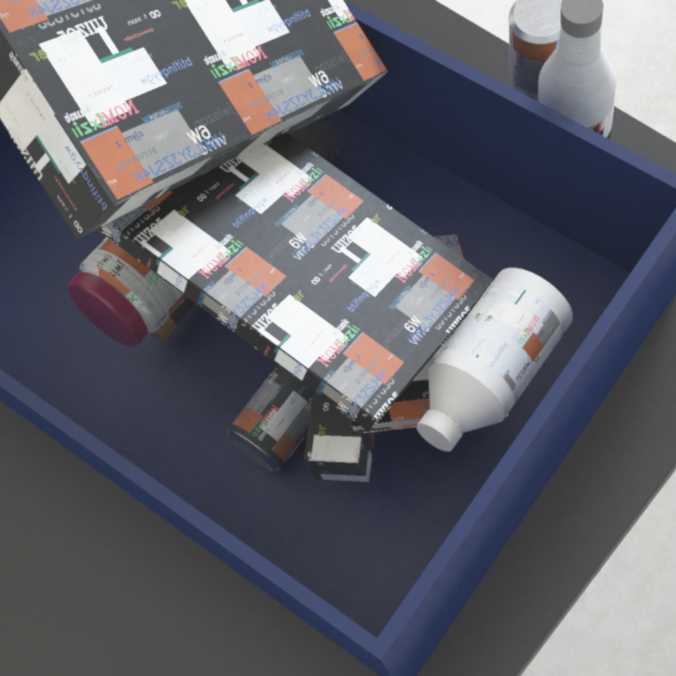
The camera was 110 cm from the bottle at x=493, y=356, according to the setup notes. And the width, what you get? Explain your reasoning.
Depth = 110.0 cm (as stated)
Opposite edges: (452, 336), (524, 388)
Size in the image = √((524 - 452)² + (388 - 336)²) = 89 px
Focal length ≈ 1270 px
Actual size = depth · size in the image / focal length = 110.0 · 89 / 1270 = 7.7 cm
